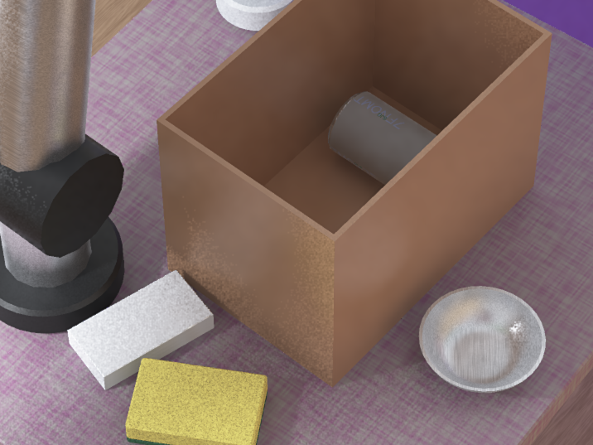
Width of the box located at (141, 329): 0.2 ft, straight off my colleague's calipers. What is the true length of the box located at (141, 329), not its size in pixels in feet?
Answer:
About 0.4 ft
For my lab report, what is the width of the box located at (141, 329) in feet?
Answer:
0.2 ft
